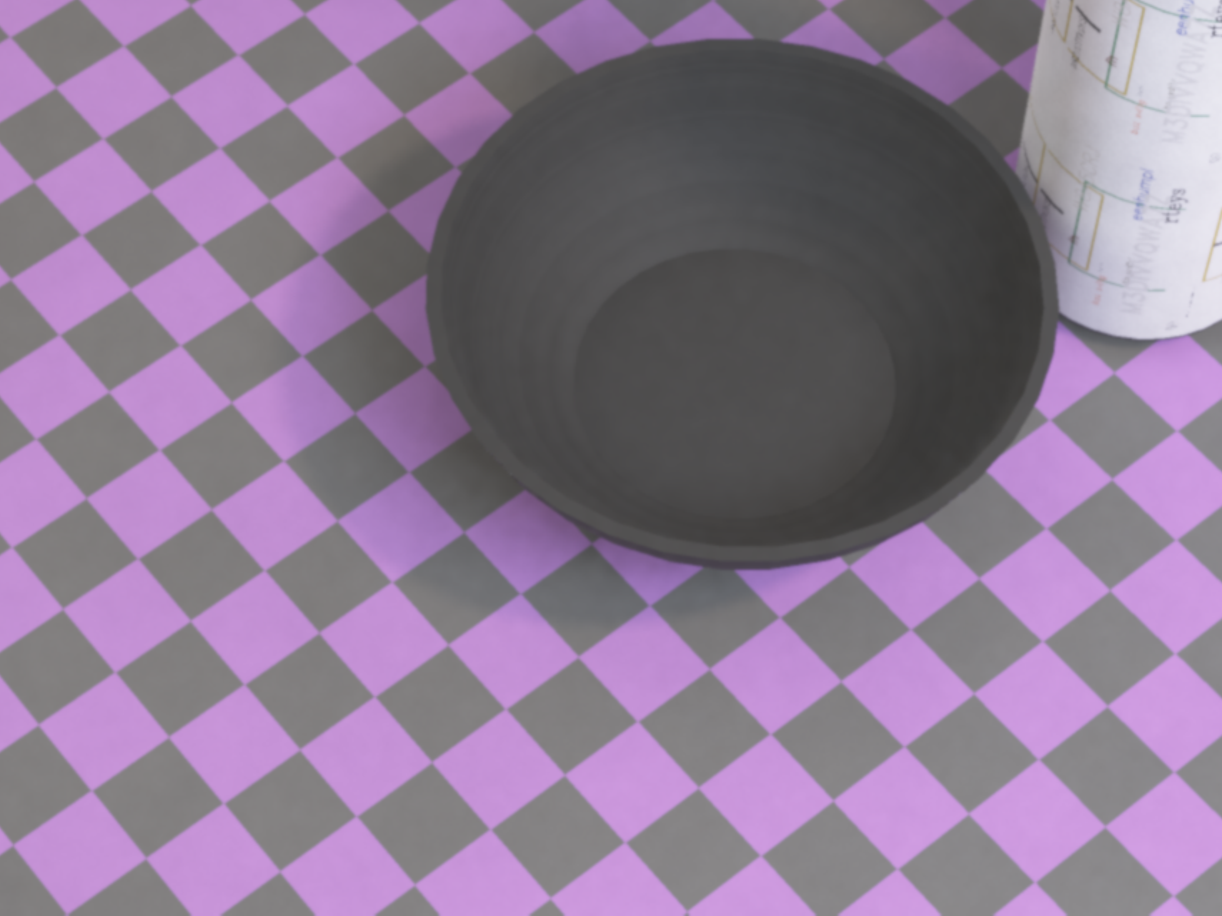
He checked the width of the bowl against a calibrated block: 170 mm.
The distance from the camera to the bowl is 970 mm.
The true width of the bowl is 170 mm.
